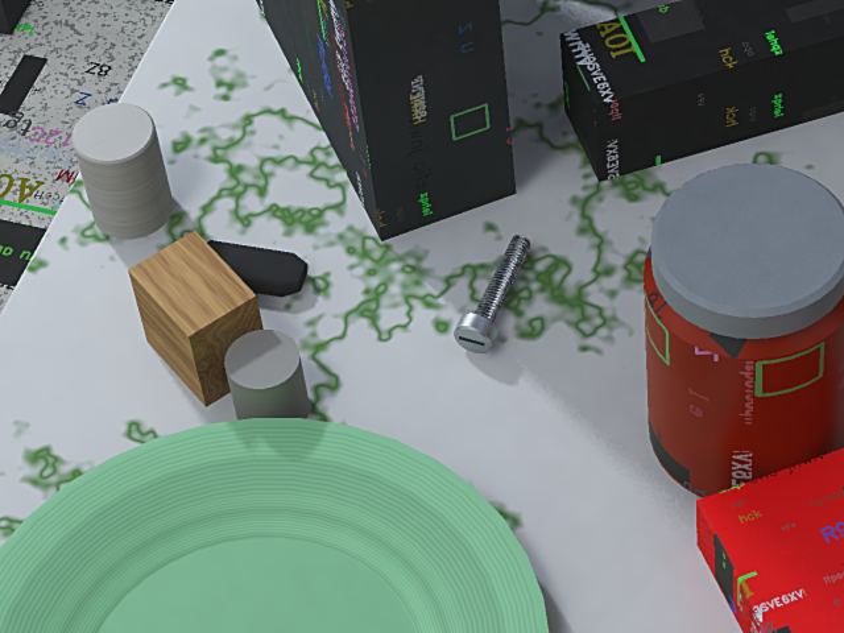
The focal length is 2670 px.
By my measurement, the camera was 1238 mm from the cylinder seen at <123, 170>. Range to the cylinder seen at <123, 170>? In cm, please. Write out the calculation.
Depth ≈ 123.8 cm (as stated)
There's nothing to calculate: the depth is 123.8 cm.
